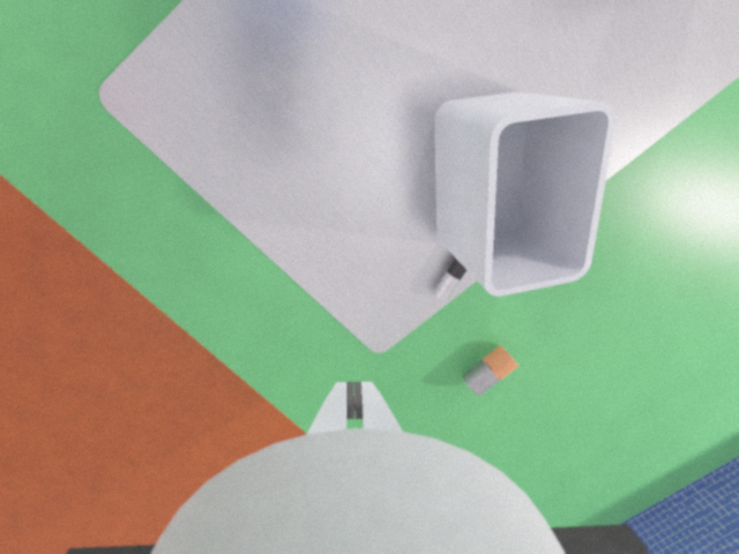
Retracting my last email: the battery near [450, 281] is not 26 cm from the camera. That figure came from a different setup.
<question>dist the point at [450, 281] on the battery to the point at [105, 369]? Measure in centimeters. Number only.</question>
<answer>119</answer>
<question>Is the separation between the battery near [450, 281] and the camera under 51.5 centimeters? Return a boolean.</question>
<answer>True</answer>
